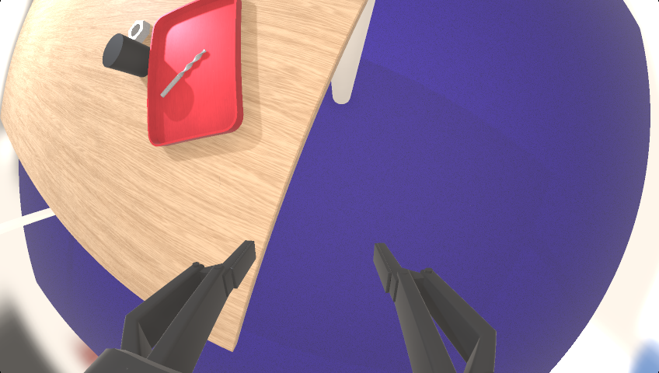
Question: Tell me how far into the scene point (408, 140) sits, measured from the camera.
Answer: 1141 millimetres

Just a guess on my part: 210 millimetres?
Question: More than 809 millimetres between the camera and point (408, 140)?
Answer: yes

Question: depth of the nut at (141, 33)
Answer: 245 millimetres

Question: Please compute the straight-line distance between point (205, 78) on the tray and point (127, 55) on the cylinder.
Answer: 136 millimetres

